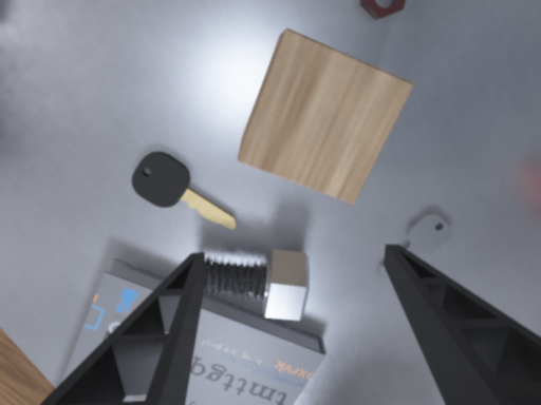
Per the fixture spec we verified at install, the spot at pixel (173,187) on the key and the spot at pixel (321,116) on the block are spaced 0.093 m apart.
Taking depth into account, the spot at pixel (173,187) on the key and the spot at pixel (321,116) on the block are 0.093 m apart.
